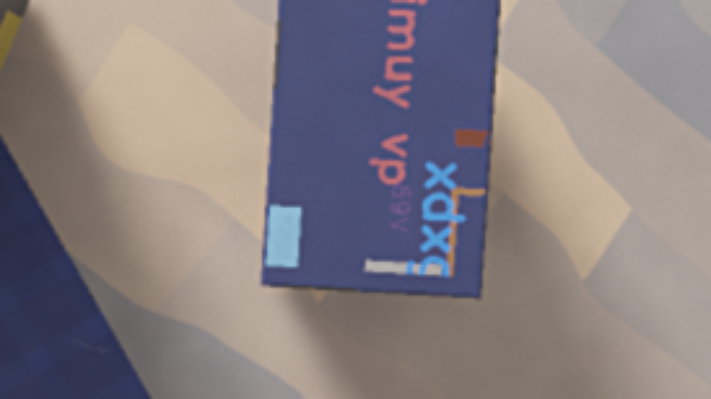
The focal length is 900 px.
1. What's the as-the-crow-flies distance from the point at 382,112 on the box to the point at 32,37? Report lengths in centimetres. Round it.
about 11 cm
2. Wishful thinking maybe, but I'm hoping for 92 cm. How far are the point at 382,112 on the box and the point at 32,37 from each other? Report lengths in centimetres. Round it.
about 11 cm
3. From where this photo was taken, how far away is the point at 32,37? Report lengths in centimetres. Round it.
about 23 cm
